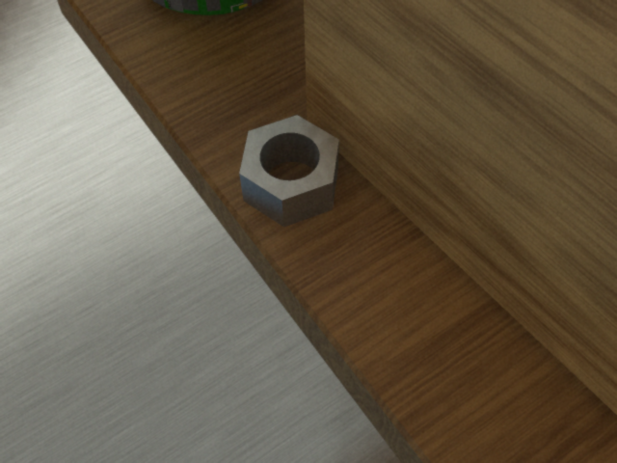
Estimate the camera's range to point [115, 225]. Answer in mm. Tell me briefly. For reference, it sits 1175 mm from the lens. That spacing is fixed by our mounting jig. 1175 mm.
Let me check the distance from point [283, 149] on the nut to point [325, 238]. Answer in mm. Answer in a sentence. It comes to 44 mm.
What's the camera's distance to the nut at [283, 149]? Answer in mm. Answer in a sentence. The camera is 353 mm from the nut at [283, 149].
